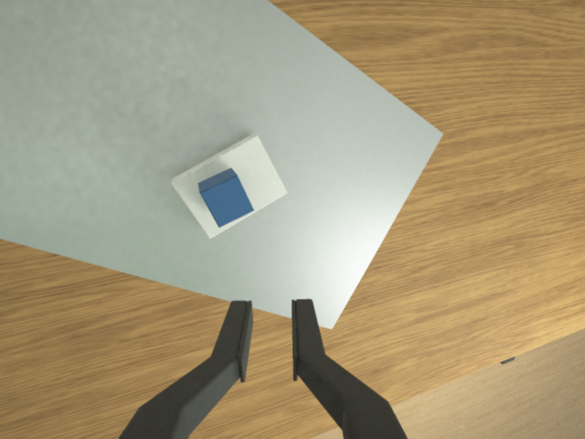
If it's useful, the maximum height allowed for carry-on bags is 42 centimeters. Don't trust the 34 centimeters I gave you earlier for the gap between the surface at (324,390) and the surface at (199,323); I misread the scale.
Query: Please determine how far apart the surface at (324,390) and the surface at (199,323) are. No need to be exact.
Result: 36 centimeters
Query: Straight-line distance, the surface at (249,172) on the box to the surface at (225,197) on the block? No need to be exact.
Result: 6 centimeters
